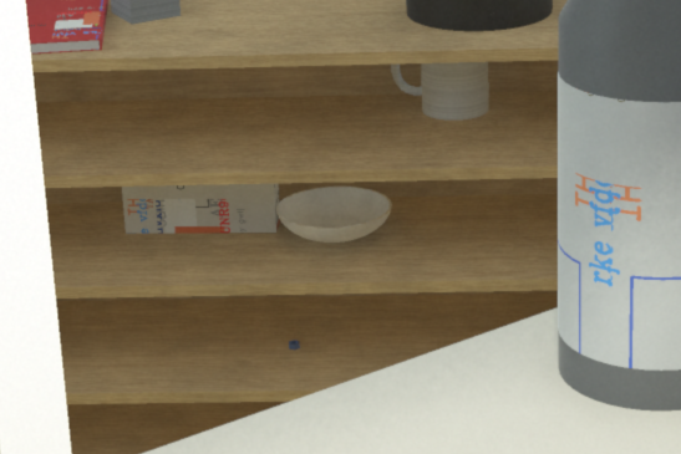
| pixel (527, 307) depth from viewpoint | 2439 millimeters |
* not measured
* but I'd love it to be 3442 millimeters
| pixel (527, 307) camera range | 2439 millimeters |
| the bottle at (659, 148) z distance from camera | 616 millimeters |
